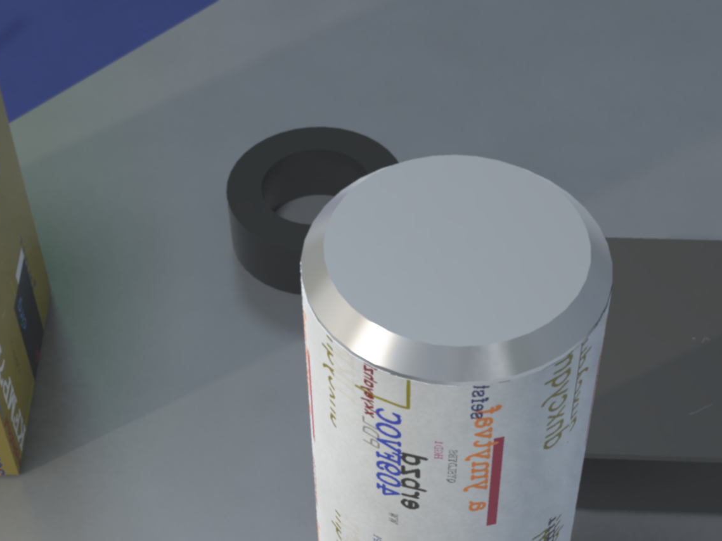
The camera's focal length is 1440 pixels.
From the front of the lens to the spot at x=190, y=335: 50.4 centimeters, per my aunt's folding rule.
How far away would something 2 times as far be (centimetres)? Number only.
100.8

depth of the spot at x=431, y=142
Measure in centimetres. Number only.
57.1

